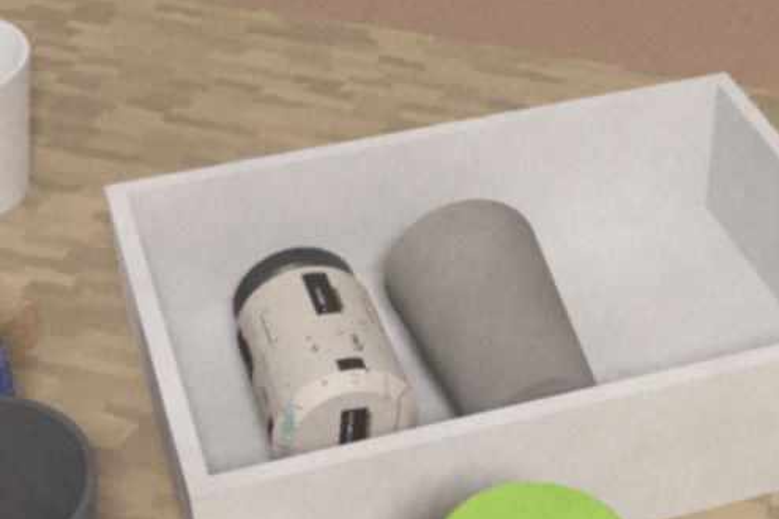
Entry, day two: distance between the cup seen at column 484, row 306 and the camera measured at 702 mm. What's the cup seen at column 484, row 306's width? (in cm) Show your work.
Depth = 70.2 cm (your figure)
Edges: (413, 339), (554, 281)
Size in pixels = sqrt((554 - 413)^2 + (339 - 281)^2) = 152 px
Focal length ≈ 1650 px
Actual size = depth * size in pixels / focal length = 70.2 * 152 / 1650 = 6.5 cm
